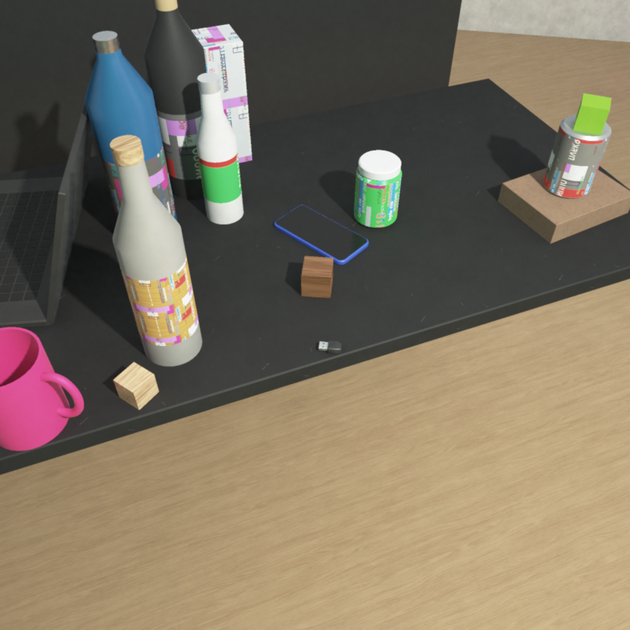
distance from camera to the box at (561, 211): 99.4 cm.
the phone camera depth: 100 cm.
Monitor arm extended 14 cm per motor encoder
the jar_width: 6.8 cm.
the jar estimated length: 11.8 cm.
